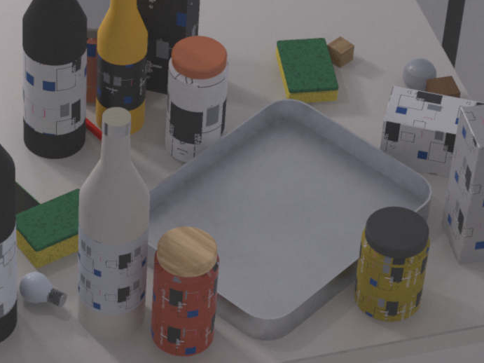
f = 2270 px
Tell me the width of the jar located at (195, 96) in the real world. 0.07m
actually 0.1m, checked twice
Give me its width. 0.1m
